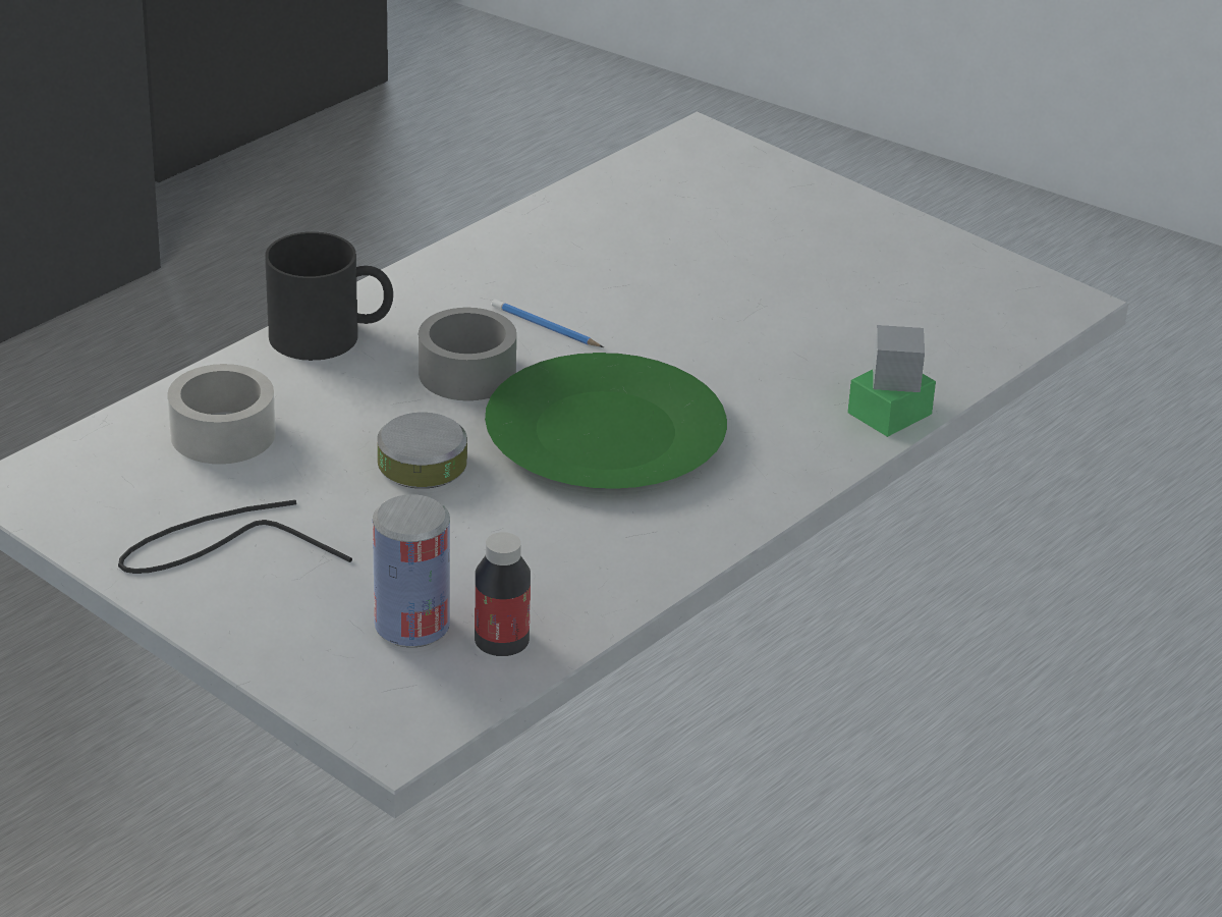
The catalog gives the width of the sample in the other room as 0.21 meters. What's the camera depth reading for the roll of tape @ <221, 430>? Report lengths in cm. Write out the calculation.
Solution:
Physical size ~ 9.8 cm
Edges: (170, 417), (274, 410)
Size in pixels = sqrt((274 - 170)**2 + (417 - 410)**2) = 104 px
Focal length ~ 2730 px
Depth = focal length * physical size / size in pixels = 2730 * 9.8 / 104 = 257.3 cm
